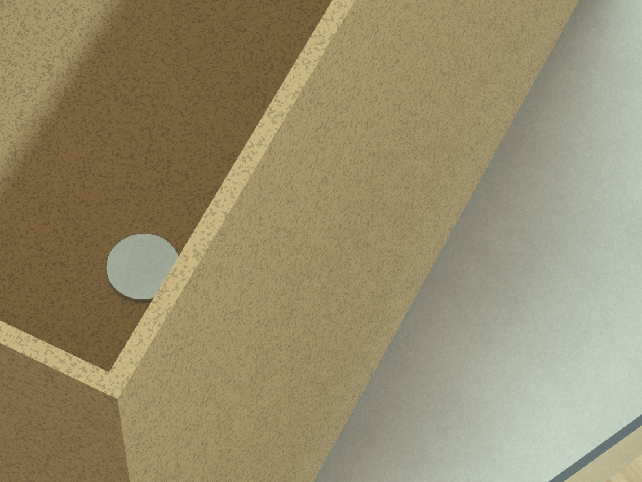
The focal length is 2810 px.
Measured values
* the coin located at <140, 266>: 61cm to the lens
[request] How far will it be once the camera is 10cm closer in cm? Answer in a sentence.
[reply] That comes to 51cm.
